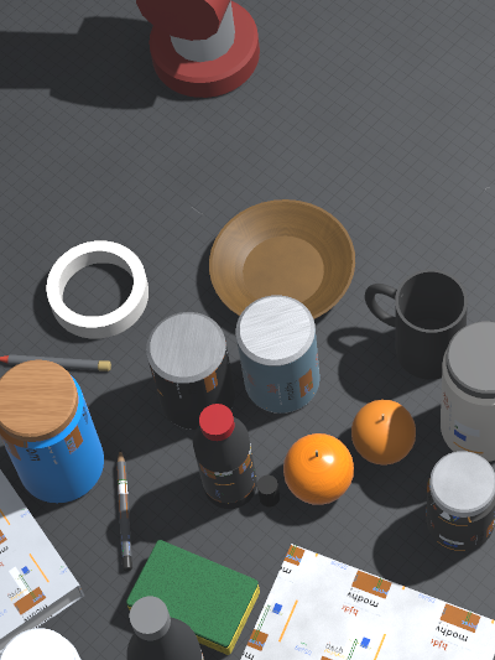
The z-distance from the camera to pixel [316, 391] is 5.6 ft.
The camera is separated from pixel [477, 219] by 5.8 ft.
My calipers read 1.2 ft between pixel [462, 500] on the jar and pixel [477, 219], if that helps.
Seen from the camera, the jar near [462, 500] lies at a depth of 5.1 ft.
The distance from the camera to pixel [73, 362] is 5.7 ft.
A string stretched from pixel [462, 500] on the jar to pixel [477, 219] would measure 1.2 ft.
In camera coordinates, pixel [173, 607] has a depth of 5.2 ft.
